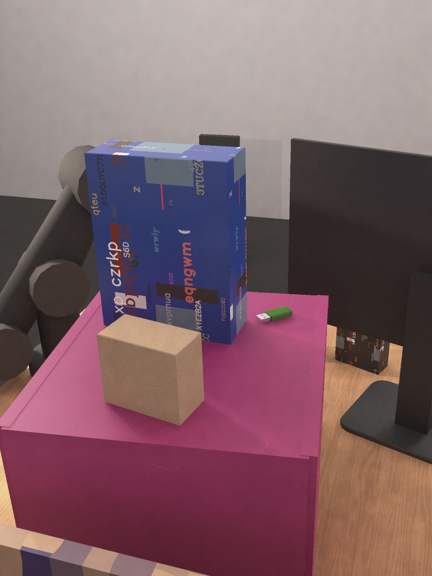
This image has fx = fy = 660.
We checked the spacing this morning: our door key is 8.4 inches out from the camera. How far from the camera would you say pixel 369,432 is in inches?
42.9 inches
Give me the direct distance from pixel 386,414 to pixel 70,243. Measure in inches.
24.7 inches
